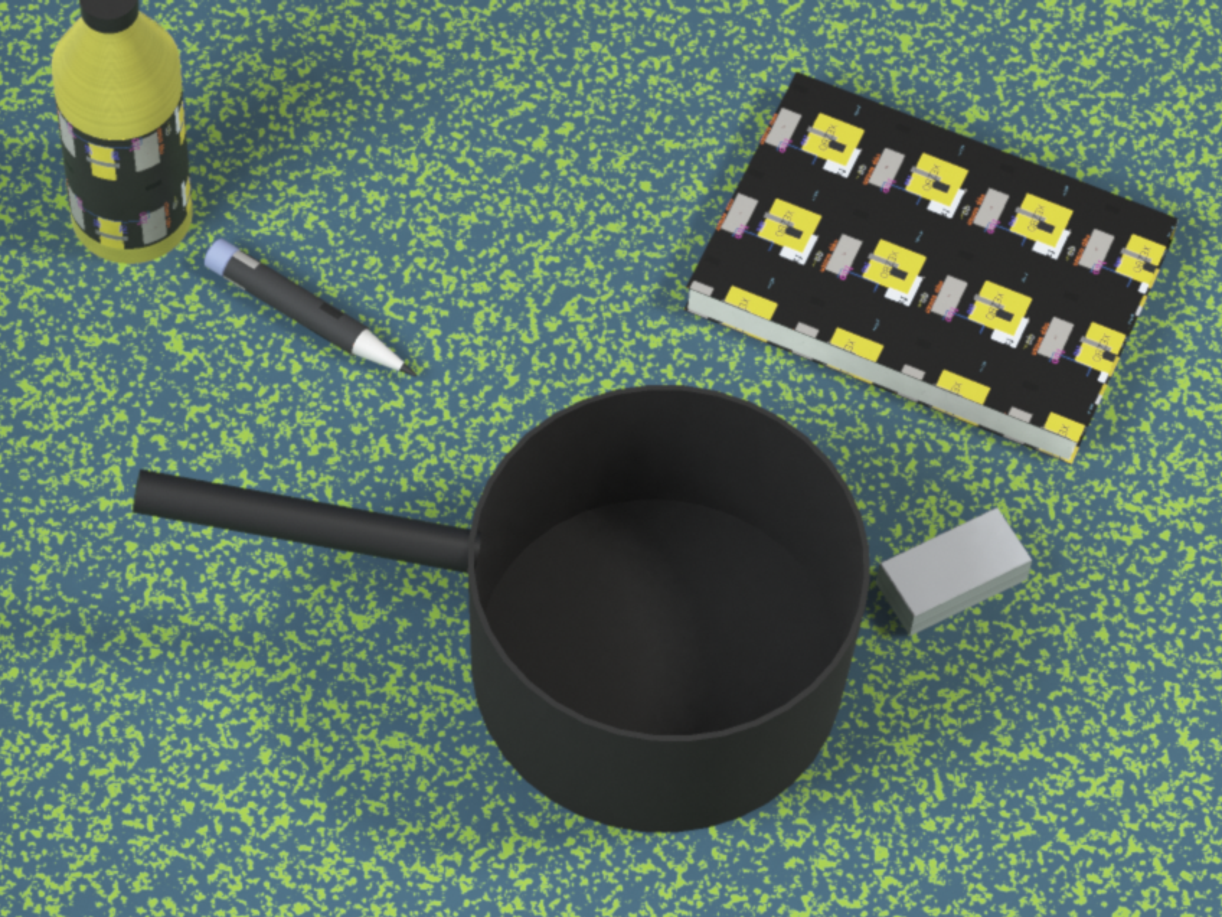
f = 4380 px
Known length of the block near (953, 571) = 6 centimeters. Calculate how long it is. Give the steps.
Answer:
Real span = 6.0 cm (given)
Answer: 6.0 cm
